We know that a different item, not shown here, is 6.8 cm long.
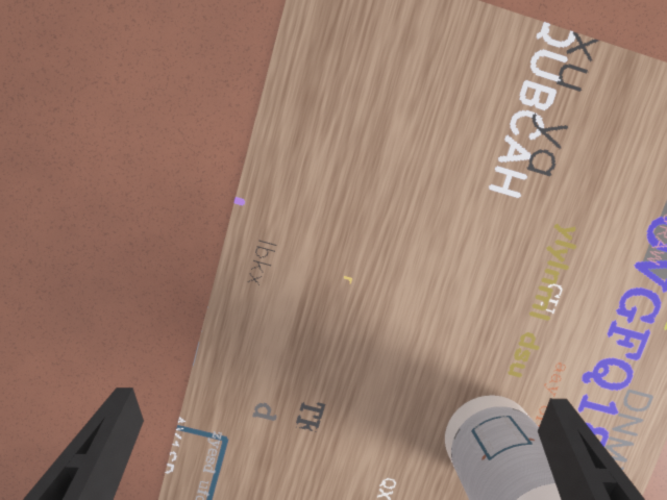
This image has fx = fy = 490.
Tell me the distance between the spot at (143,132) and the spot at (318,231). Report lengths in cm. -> 11.5 cm
